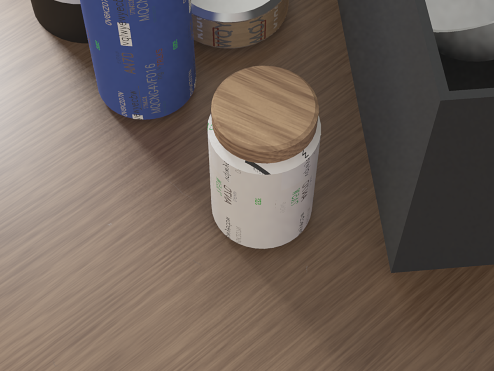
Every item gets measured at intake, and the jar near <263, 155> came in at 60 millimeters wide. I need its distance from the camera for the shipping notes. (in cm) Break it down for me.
Actual span ≈ 6.0 cm (given)
Edges: (209, 157), (318, 157)
Span in pixels = 318 - 209 = 109 px
Focal length ≈ 950 px
Distance = focal length · actual span / span in pixels = 950 · 6.0 / 109 = 52.3 cm
